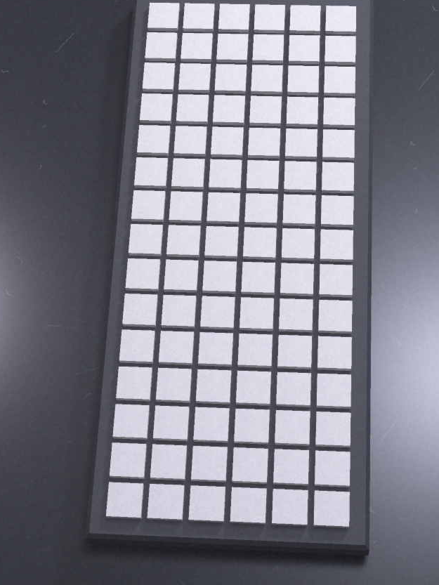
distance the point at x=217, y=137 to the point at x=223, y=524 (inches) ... 7.9
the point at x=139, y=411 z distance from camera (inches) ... 25.9
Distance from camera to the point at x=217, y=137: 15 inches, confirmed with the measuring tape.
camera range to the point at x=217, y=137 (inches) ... 15
